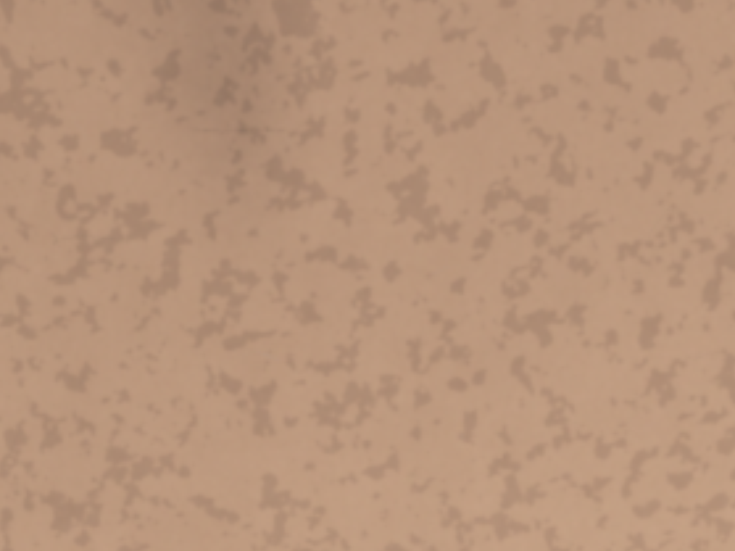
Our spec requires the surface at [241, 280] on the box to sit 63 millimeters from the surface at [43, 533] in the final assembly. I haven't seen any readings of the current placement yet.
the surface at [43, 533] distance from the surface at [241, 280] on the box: 56 millimeters
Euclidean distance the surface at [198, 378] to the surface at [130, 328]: 14 millimeters
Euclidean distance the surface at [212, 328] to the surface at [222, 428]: 18 millimeters
